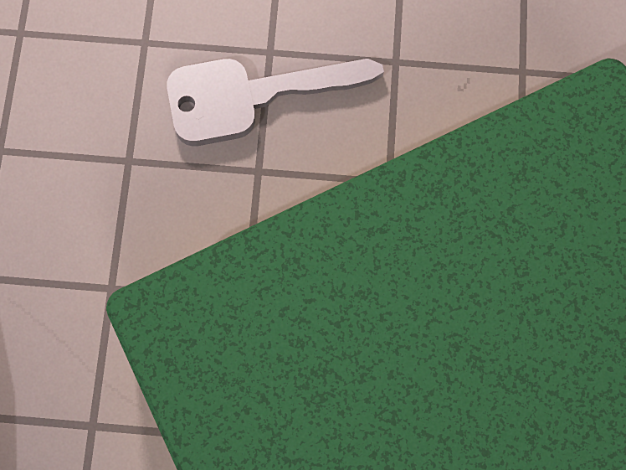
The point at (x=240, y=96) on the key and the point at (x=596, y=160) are 8cm apart.
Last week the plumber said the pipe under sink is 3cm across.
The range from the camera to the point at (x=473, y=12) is 22cm.
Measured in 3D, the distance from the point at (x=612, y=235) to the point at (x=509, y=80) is 5cm.
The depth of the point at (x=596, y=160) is 18cm.
